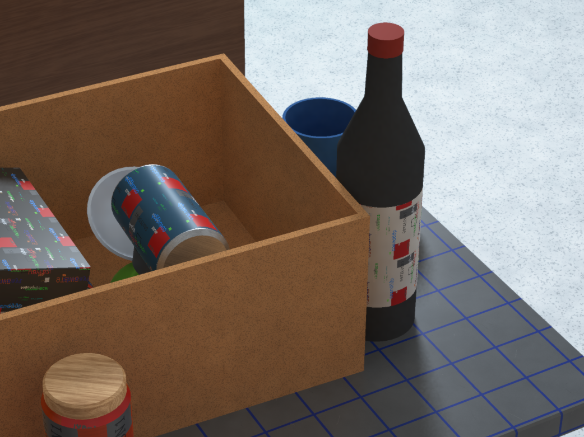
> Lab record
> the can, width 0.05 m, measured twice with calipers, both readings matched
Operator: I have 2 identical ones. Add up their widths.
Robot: It works out to 0.1 m.
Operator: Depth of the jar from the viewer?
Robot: It's 0.94 m away.
